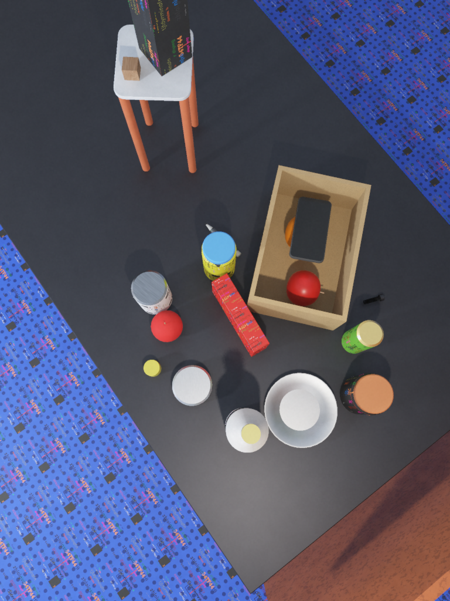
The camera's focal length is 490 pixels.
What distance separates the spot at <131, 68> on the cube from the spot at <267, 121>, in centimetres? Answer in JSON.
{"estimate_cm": 43.6}
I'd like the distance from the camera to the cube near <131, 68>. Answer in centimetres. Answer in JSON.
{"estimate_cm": 86.1}
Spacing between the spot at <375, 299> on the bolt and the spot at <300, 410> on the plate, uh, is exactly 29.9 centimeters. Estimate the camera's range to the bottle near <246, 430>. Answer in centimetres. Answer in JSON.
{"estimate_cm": 76}
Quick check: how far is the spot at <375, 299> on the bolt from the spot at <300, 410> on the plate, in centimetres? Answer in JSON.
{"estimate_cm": 29.9}
